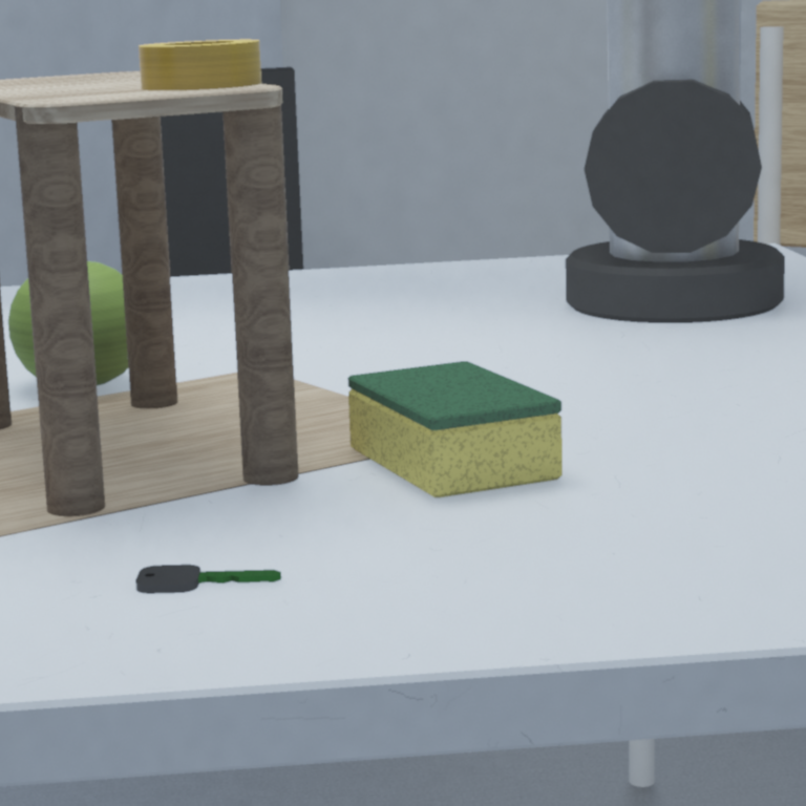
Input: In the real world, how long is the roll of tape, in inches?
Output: 2.1 in
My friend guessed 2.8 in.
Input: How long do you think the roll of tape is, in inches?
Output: 2.1 in
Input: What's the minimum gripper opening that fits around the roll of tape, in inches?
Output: 0.8 in
